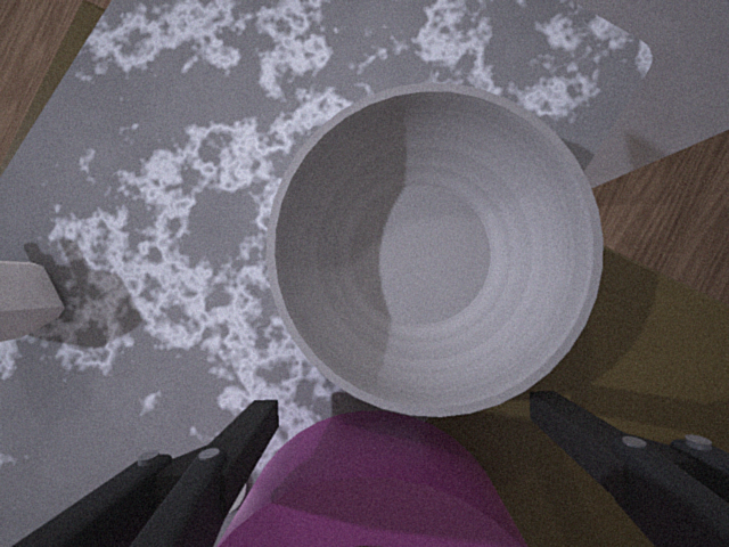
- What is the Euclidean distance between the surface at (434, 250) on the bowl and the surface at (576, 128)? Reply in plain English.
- Straight-line distance, the surface at (434, 250) on the bowl to the surface at (576, 128): 0.08m.
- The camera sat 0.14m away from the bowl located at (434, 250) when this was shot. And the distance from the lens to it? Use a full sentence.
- The distance from the camera to the bowl located at (434, 250) is 0.14m.
